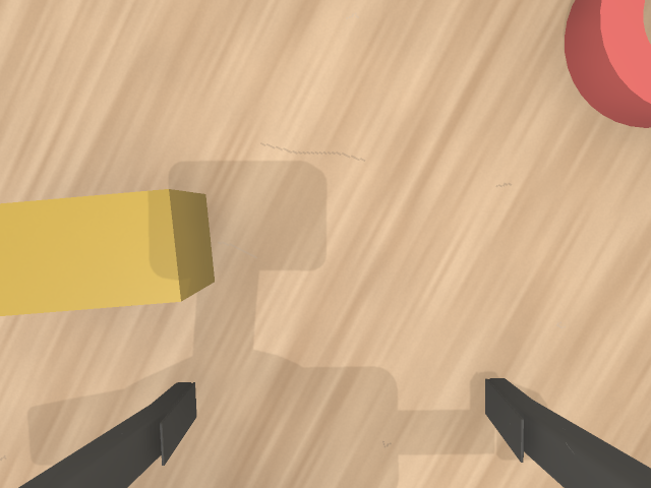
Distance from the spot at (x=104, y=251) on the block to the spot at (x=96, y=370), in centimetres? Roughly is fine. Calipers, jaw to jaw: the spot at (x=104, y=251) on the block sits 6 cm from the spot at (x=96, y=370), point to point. 6 cm
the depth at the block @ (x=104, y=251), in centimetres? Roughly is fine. 12 cm
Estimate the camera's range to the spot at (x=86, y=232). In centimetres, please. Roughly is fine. 12 cm
